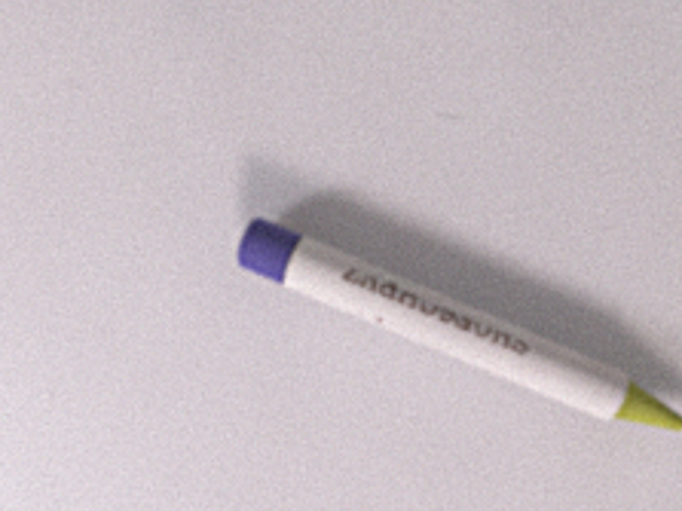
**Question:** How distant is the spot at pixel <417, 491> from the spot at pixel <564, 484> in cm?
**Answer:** 4.9 cm

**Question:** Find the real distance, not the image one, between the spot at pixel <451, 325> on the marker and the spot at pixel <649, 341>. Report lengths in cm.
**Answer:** 6.5 cm

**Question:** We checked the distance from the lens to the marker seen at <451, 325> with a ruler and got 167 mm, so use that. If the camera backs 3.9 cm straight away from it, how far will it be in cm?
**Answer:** 20.6 cm

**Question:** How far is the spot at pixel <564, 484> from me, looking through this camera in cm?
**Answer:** 17.7 cm

